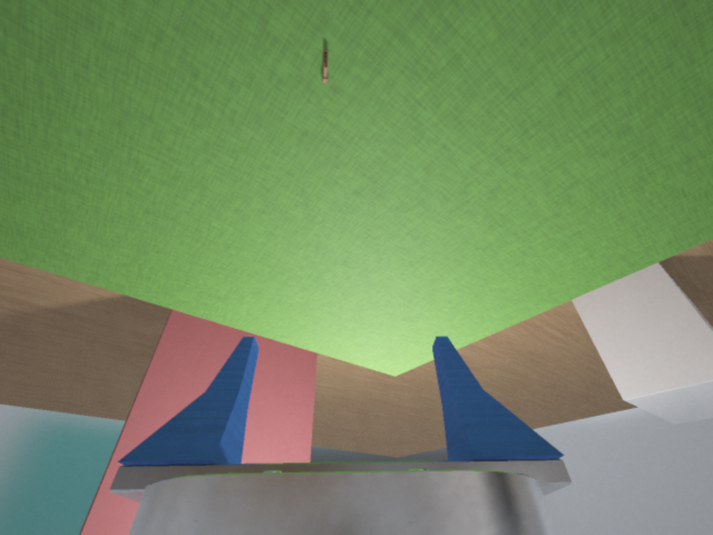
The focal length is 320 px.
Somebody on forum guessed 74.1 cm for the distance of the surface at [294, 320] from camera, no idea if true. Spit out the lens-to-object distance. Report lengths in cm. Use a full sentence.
Relative to the camera, the surface at [294, 320] sits at a depth of 68.1 cm.
